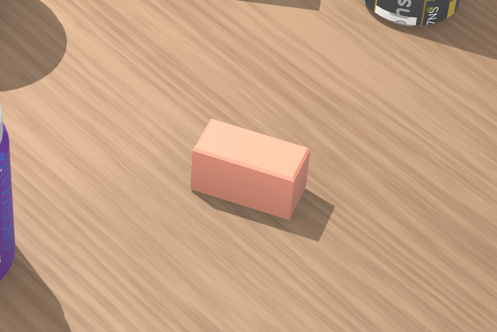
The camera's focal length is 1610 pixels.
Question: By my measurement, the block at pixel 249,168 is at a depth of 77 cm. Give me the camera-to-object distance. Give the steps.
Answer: Depth = 77.0 cm (as stated)
So the depth is 77.0 cm.
